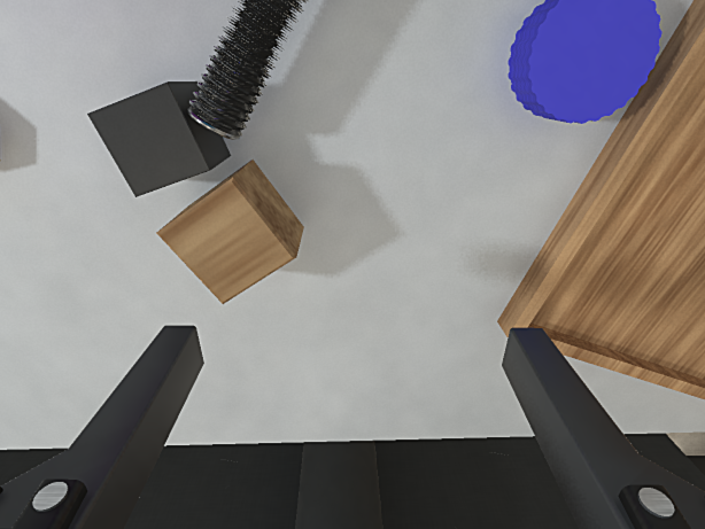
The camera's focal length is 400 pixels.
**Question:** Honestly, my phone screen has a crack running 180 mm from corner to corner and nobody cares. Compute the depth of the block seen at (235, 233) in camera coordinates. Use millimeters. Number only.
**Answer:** 145

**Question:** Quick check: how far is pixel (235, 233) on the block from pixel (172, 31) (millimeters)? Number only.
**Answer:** 79

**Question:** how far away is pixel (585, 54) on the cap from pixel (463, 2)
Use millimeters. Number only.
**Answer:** 47

